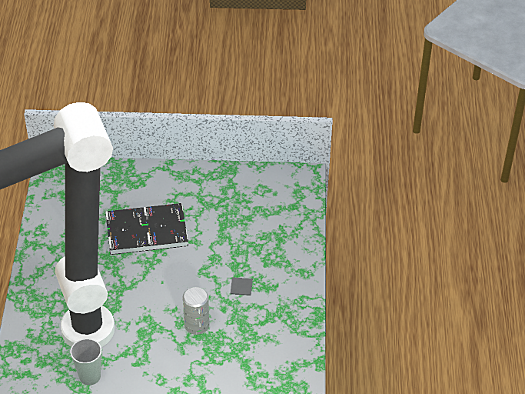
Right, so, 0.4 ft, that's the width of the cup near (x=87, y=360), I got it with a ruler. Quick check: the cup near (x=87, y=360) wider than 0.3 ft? Yep
